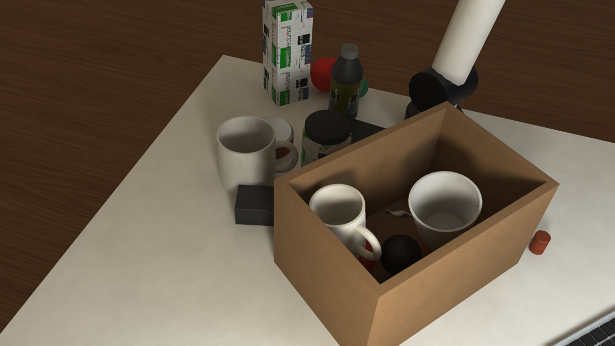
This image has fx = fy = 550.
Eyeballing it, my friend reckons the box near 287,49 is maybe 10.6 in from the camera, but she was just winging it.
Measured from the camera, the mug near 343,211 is 29 in away.
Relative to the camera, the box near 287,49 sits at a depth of 38.3 in.
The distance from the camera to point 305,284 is 28.7 in.
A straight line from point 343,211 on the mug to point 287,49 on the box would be 14.5 in long.
